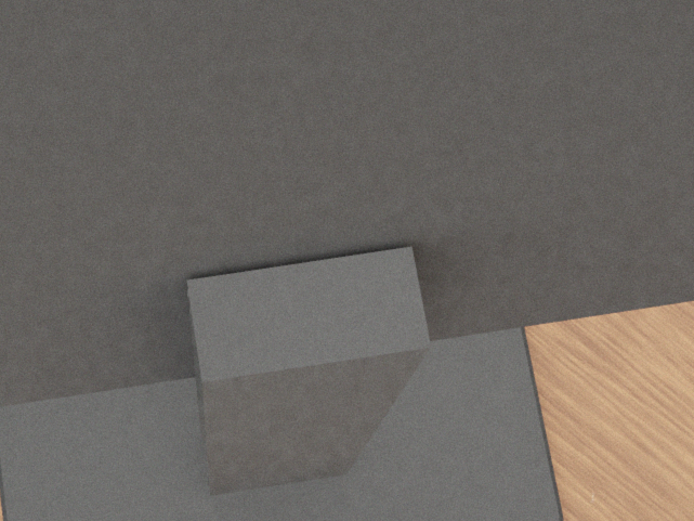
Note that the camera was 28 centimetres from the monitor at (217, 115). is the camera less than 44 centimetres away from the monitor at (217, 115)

yes

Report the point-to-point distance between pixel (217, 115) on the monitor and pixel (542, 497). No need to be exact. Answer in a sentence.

I get 41 centimetres.

